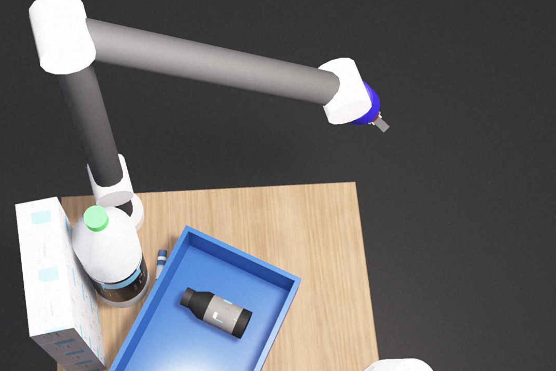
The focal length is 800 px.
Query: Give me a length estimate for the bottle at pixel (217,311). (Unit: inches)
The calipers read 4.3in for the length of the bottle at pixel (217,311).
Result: 4.3in.
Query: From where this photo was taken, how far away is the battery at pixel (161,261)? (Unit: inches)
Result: It's 50.6in away.
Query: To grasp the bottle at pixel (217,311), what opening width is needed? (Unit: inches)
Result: 1.7in
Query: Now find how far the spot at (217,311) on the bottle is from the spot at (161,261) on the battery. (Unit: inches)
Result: I get 5.2in.
